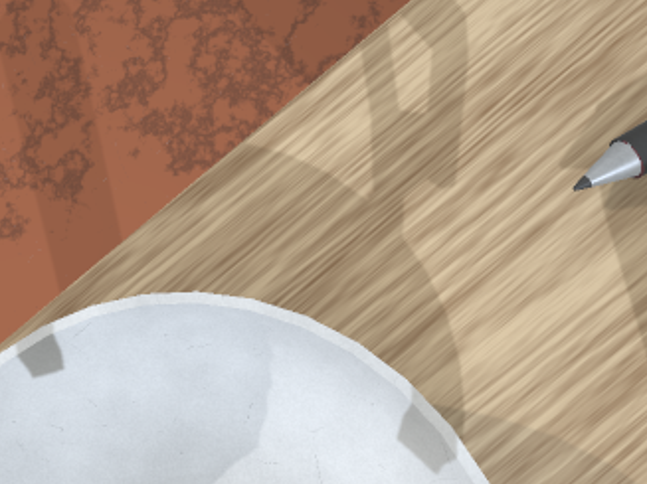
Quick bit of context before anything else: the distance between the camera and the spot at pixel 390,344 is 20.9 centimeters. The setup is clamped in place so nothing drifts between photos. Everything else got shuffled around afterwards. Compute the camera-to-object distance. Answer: 20.9 centimeters
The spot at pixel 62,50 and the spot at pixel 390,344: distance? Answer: 107.3 centimeters
